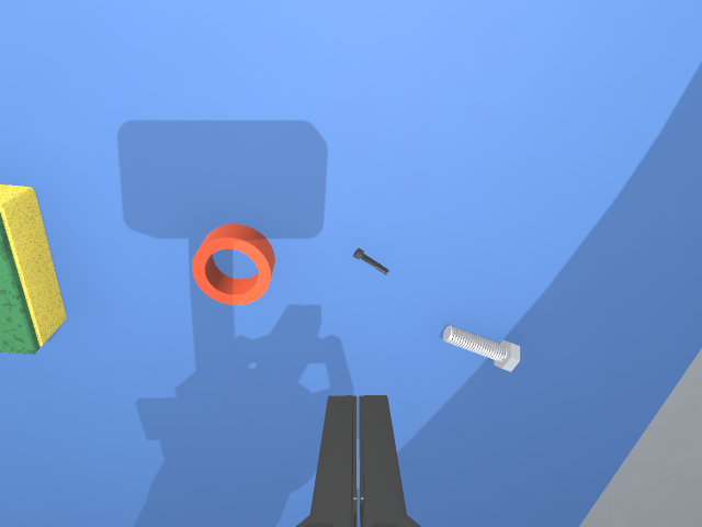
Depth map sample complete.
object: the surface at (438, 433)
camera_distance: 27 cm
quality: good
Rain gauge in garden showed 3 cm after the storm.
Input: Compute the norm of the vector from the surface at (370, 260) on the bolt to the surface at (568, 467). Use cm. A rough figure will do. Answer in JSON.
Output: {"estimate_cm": 19}
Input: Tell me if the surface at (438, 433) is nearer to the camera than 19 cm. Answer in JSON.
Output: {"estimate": false}
